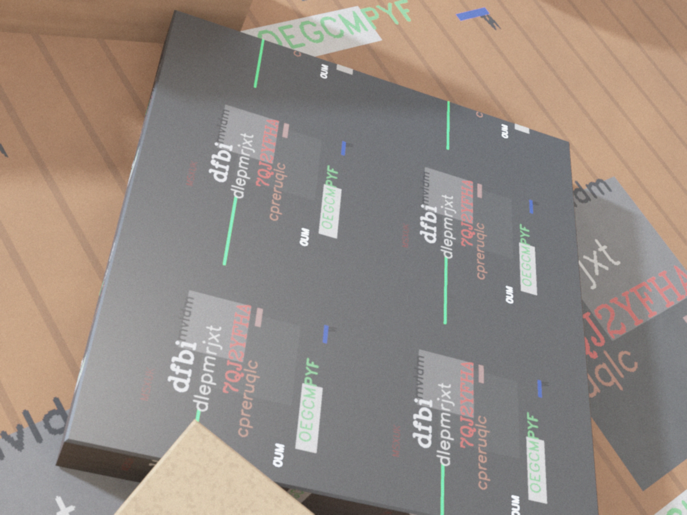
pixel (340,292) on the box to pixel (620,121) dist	208 mm
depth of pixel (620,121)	457 mm
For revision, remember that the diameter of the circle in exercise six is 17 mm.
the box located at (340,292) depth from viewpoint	319 mm
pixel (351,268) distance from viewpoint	326 mm
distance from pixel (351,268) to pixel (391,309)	20 mm
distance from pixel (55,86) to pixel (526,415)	205 mm
